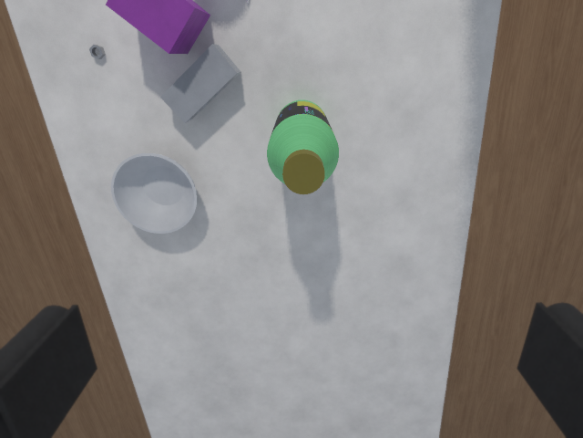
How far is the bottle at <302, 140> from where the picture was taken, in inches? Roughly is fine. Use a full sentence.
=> Relative to the camera, the bottle at <302, 140> sits at a depth of 11 inches.
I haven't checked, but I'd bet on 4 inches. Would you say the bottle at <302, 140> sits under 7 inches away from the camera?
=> No.
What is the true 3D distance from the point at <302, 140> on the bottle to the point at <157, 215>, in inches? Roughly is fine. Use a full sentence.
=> The straight-line distance between the point at <302, 140> on the bottle and the point at <157, 215> is 10 inches.
